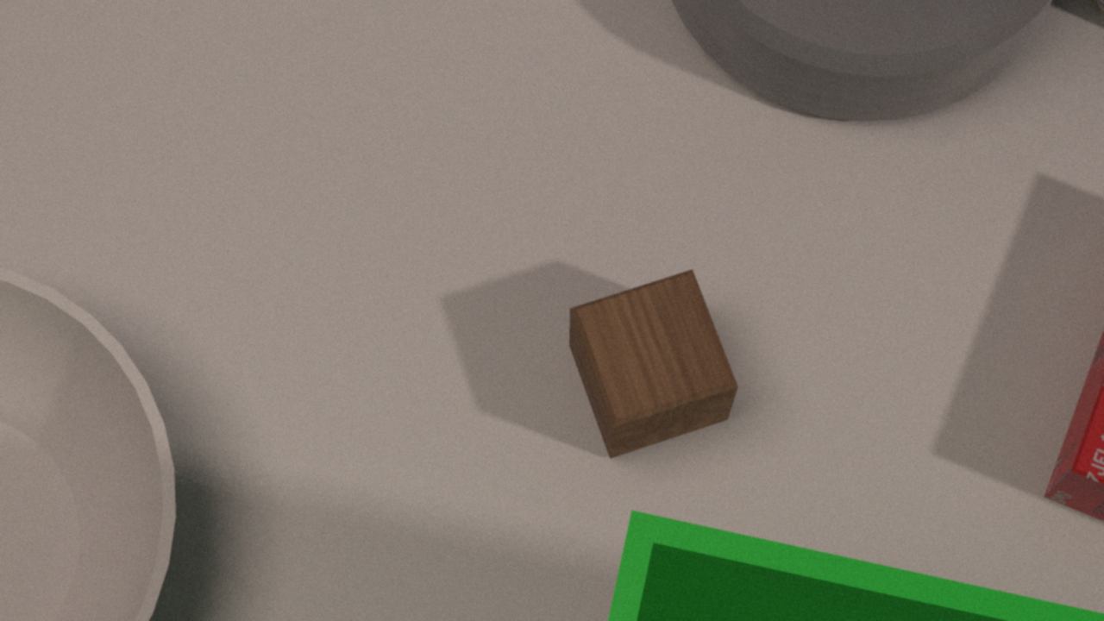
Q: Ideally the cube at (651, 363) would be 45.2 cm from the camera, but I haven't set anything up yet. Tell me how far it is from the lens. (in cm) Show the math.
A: Physical span ≈ 3.6 cm
Opposite edges: (584, 385), (719, 340)
Apparent span = √((719 − 584)² + (385 − 340)²) = 142 px
Focal length ≈ 1860 px
Distance = focal length × physical span / apparent span = 1860 × 3.6 / 142 = 47.2 cm
